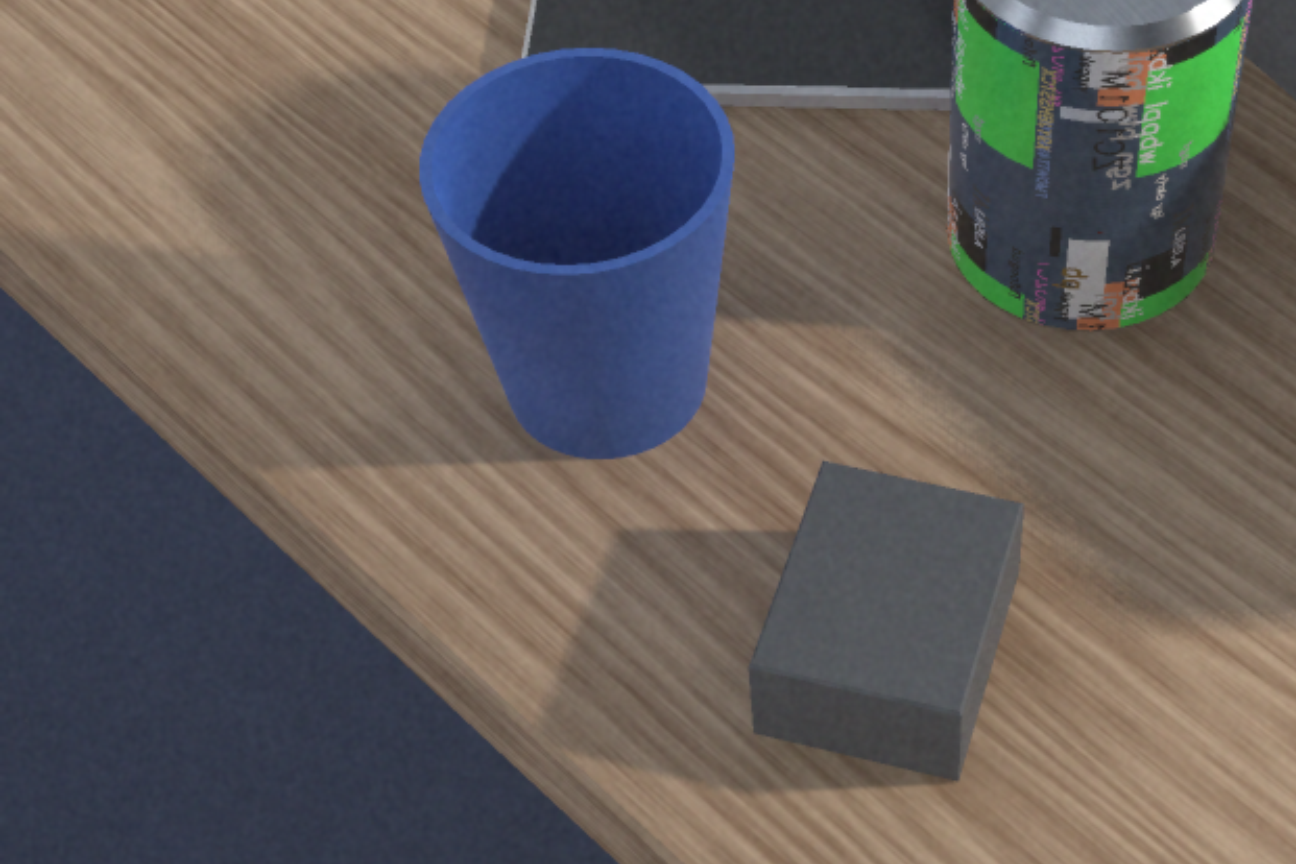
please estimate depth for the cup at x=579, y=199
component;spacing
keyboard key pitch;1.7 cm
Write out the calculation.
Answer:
True size ~ 10.2 cm
Opposite edges: (532, 55), (685, 423)
Size in the image = sqrt((685 - 532)**2 + (423 - 55)**2) = 399 px
Focal length ~ 2520 px
Depth = focal length * true size / size in the image = 2520 * 10.2 / 399 = 64.4 cm
